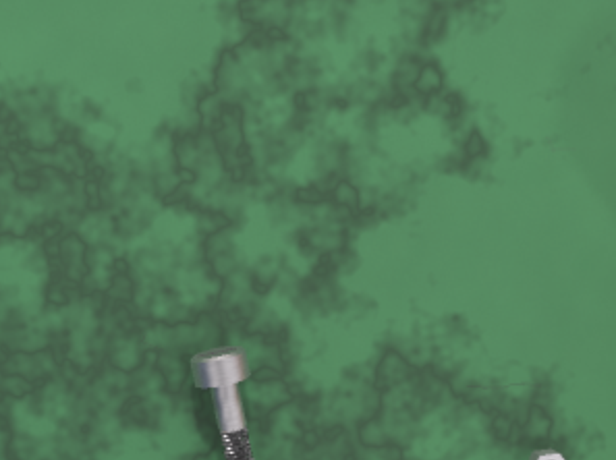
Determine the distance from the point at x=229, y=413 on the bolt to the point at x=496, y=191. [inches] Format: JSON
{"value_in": 3.8}

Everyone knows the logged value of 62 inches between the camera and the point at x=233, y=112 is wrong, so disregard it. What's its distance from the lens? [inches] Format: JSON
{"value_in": 9.2}

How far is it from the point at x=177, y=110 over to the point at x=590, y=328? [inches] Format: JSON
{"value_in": 5.2}

